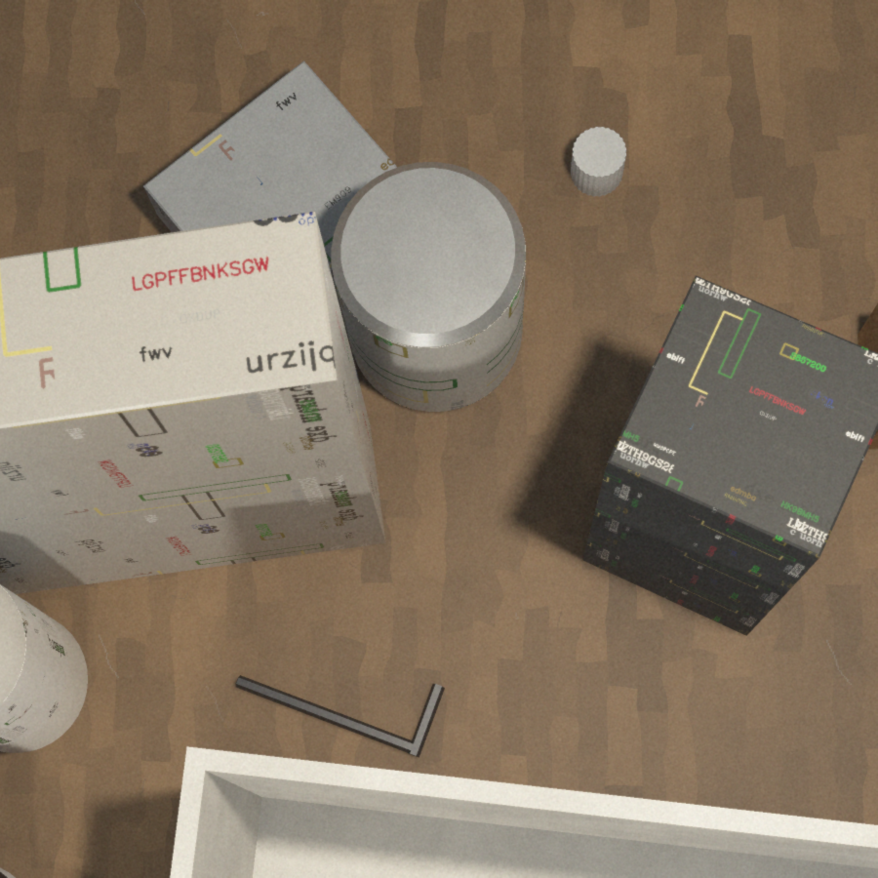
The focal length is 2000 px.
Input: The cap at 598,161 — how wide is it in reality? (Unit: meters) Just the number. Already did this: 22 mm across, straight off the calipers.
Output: 0.022
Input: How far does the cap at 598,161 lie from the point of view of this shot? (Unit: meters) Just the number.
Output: 0.857
